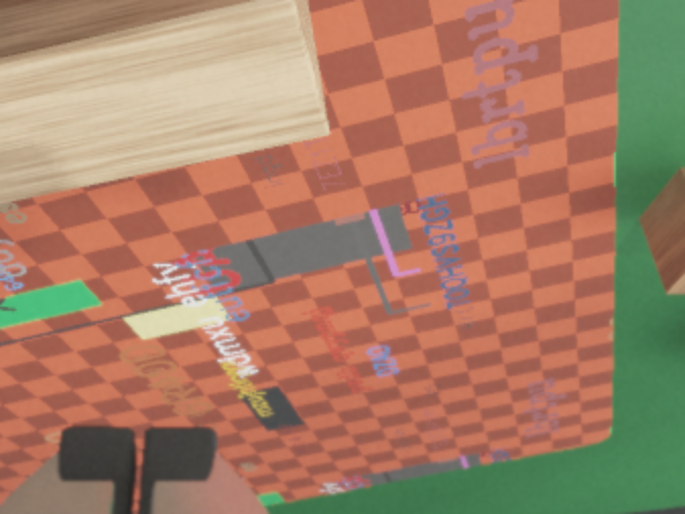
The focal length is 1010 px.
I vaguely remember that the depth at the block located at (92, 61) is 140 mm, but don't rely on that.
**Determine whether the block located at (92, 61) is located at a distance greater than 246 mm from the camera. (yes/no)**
no

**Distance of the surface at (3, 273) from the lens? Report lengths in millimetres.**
320

